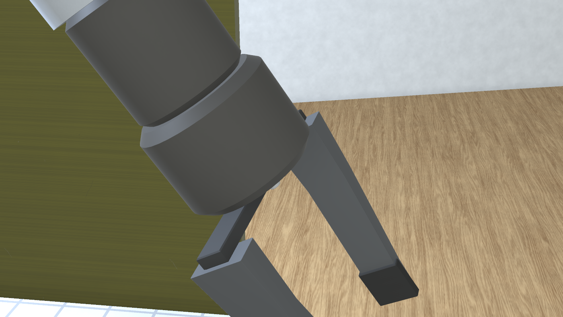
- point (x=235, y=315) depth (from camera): 273 mm.
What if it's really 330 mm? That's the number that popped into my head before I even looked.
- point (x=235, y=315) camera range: 273 mm.
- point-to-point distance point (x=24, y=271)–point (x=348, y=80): 3072 mm.
